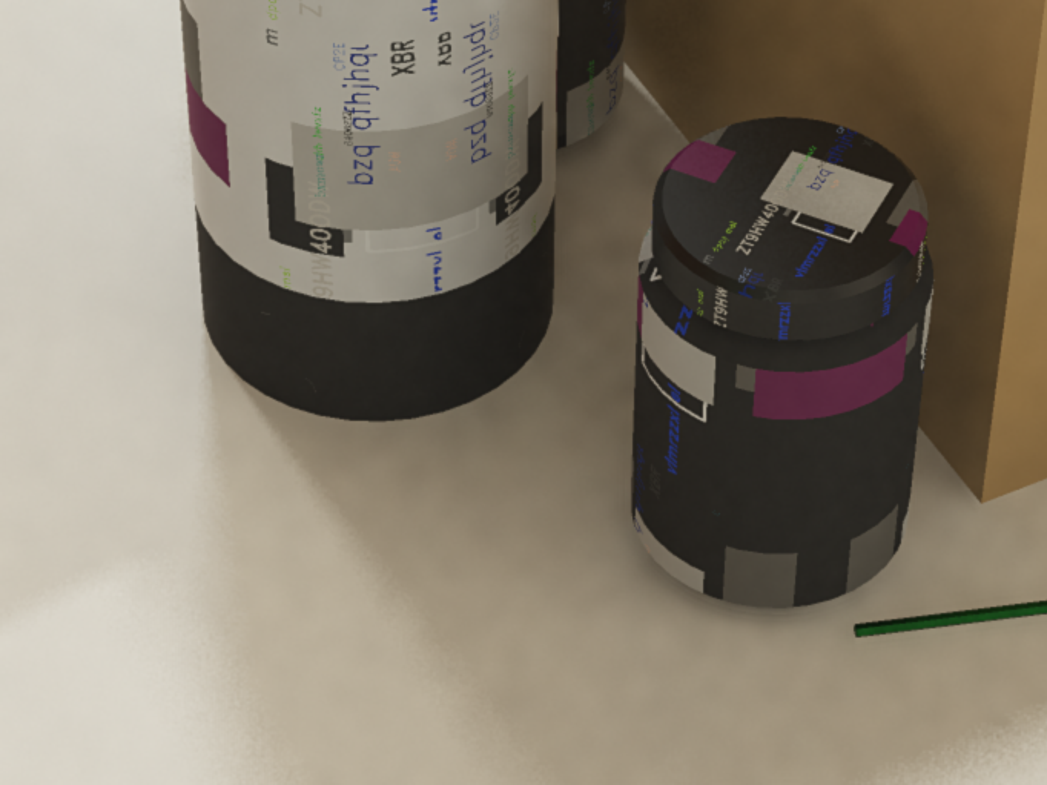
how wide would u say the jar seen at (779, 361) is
6.4 cm
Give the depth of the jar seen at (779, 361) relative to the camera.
82.8 cm
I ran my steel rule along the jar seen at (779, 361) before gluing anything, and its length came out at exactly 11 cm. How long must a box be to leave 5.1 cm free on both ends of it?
21.2 cm
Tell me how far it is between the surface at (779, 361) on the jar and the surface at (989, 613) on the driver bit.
9.4 cm
